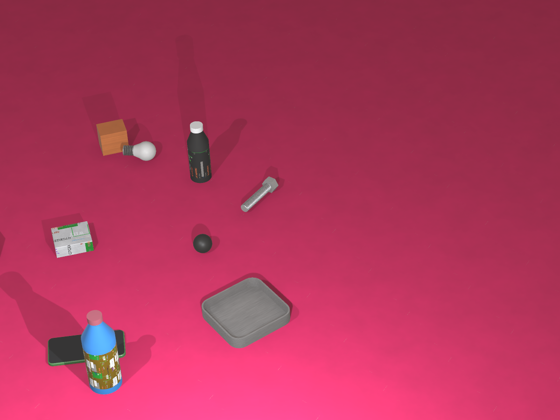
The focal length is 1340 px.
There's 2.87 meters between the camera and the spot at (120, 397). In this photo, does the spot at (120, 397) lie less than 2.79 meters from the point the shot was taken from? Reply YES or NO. NO.
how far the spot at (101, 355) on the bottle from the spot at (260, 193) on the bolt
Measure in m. 0.72 meters.
